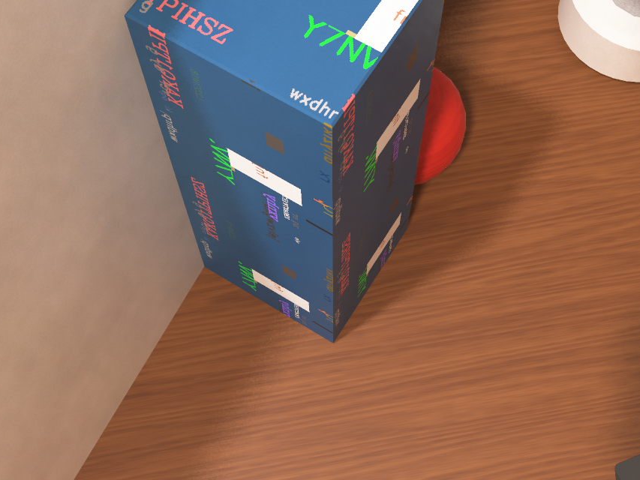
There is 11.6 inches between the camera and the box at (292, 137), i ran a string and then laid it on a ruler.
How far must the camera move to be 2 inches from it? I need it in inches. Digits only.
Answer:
9.6
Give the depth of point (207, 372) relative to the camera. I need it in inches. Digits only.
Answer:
17.7
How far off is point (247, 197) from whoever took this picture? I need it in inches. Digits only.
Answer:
14.1
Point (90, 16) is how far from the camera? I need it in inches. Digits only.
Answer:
10.8
